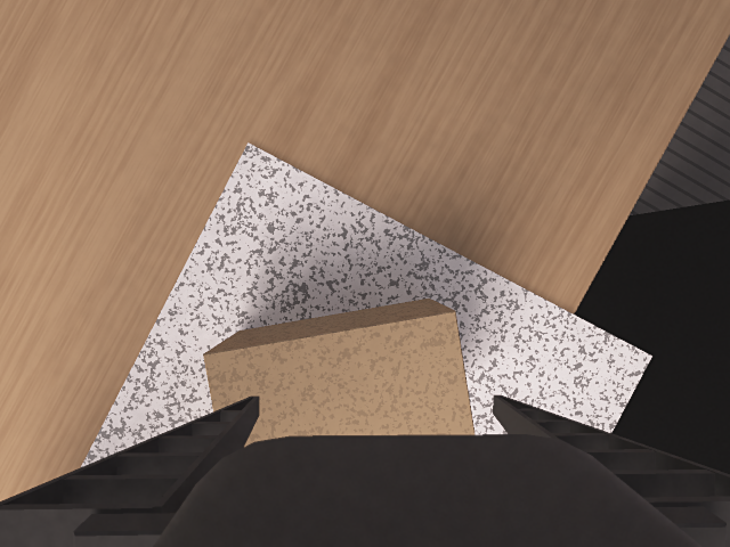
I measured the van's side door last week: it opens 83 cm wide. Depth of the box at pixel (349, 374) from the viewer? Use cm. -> 28.8 cm.
